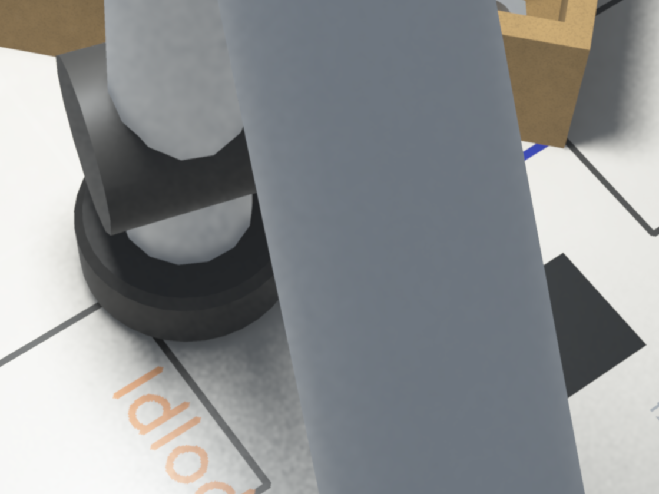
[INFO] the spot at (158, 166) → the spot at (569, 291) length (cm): 21.1
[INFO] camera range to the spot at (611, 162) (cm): 81.5
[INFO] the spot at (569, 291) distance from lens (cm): 78
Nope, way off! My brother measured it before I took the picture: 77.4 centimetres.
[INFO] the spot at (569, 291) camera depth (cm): 77.4
